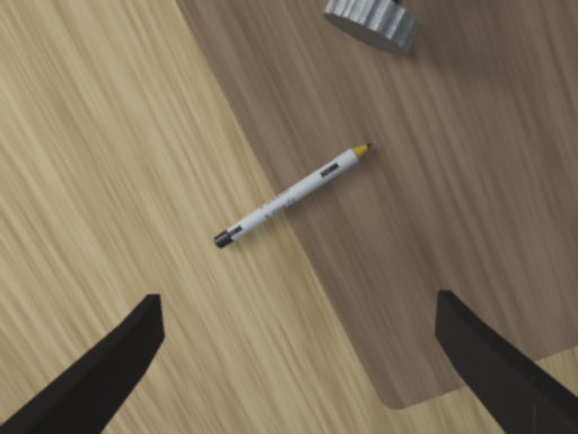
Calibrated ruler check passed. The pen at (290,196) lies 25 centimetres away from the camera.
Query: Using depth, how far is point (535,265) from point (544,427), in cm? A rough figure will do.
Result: It comes to 20 centimetres.
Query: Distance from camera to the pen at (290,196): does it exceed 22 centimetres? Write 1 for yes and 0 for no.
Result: 1
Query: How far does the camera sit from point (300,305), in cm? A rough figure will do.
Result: 28 centimetres from the camera.
